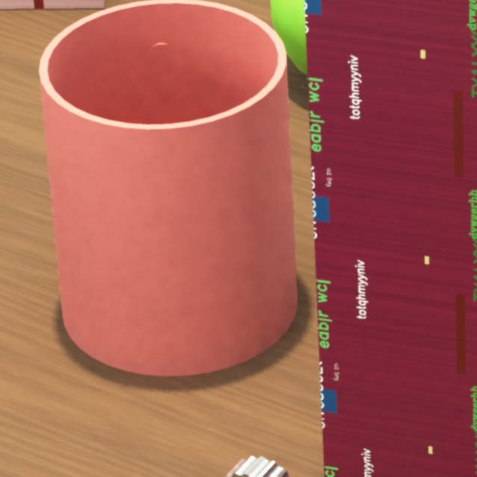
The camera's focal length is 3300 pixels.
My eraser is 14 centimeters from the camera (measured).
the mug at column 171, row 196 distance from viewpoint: 121 centimeters
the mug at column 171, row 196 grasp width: 9 centimeters
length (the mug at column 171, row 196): 14 centimeters
